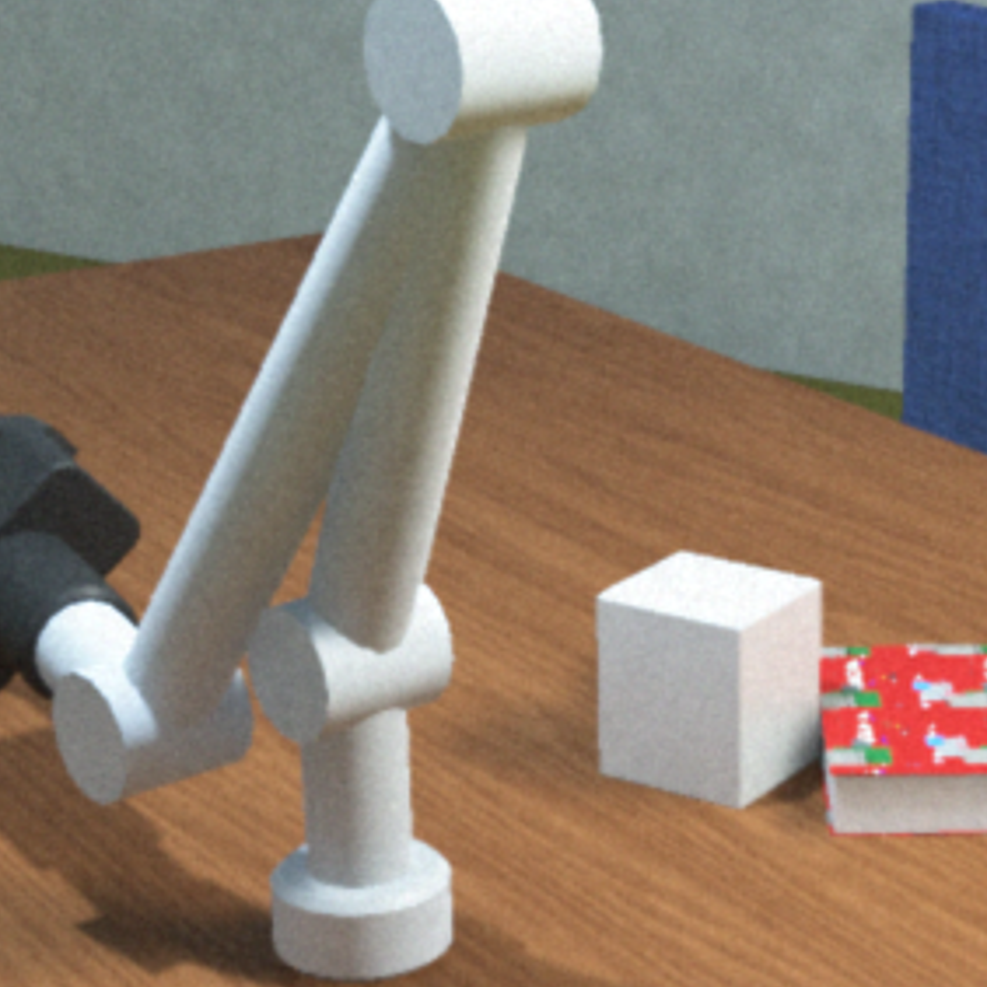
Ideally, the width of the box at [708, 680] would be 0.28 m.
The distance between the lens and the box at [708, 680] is 1.28 m.
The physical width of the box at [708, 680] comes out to 0.1 m.
